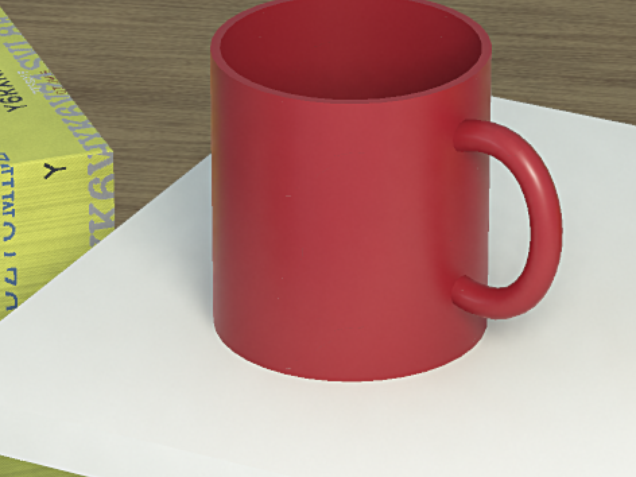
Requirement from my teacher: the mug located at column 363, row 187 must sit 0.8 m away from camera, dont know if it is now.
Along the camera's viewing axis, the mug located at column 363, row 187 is 1.4 m out.
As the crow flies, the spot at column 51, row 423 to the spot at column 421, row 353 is 0.1 m.
